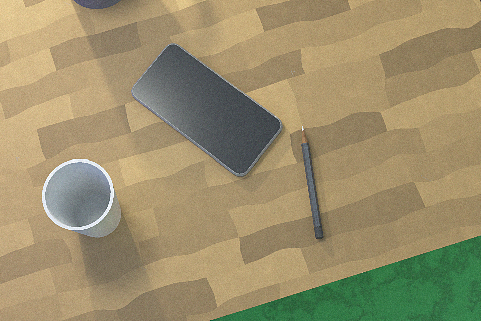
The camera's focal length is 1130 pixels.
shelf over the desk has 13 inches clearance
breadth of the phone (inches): 2.9
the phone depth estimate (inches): 45.8
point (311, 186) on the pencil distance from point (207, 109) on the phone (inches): 5.3
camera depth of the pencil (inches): 44.7
